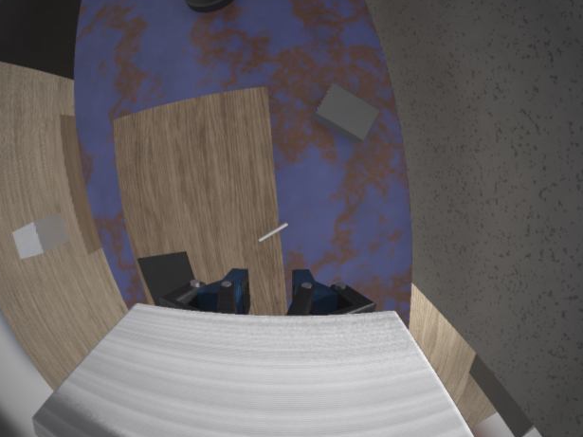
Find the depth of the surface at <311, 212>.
0.348 m

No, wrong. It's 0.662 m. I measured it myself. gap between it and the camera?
0.662 m

